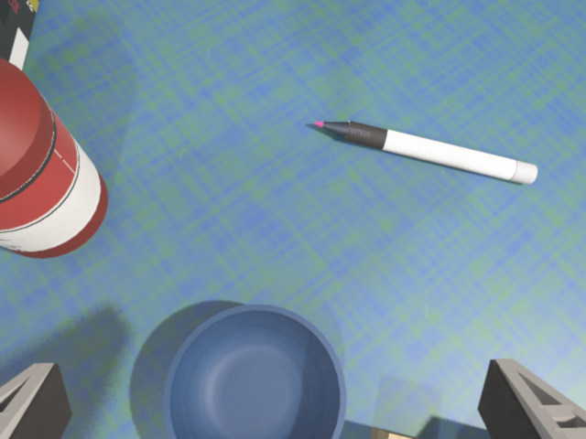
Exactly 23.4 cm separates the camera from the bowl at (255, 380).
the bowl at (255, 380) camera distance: 23.4 cm.
